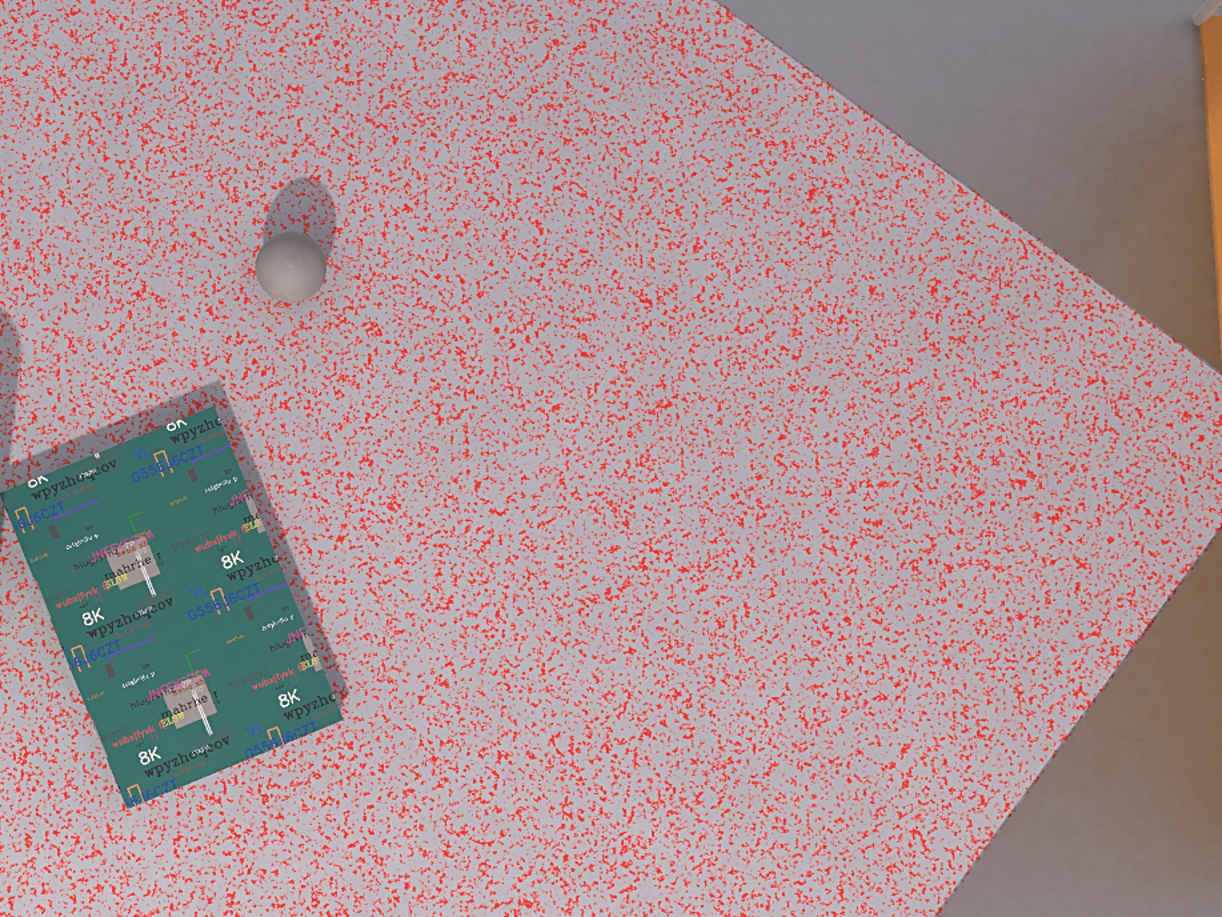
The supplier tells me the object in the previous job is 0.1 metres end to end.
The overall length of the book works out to 0.2 metres.
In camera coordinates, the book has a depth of 2.8 metres.
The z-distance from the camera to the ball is 2.8 metres.
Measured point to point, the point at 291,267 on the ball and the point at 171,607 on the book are 0.2 metres apart.
